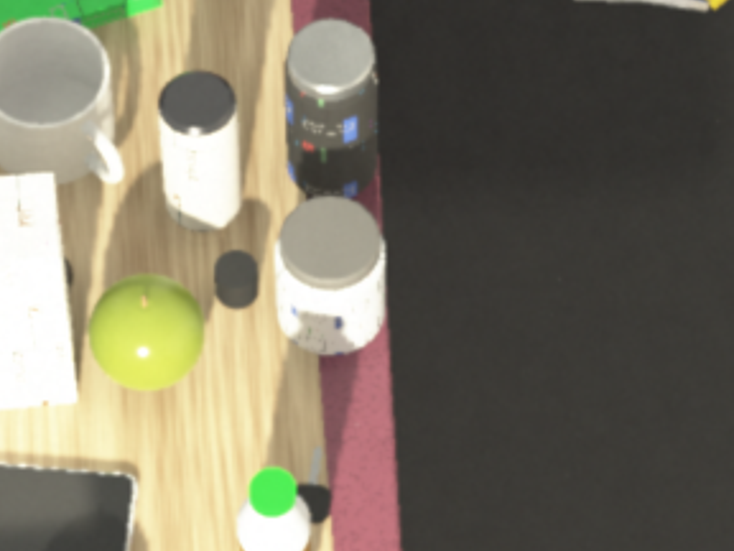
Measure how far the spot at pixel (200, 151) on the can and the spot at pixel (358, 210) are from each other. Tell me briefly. Straight line: 0.11 metres.
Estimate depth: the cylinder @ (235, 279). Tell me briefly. It's about 2.86 metres away.
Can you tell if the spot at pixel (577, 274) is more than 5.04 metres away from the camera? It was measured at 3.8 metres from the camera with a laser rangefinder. No.
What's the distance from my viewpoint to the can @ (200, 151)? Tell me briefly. It's 2.81 metres away.
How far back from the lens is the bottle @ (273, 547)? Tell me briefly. That's 2.67 metres.
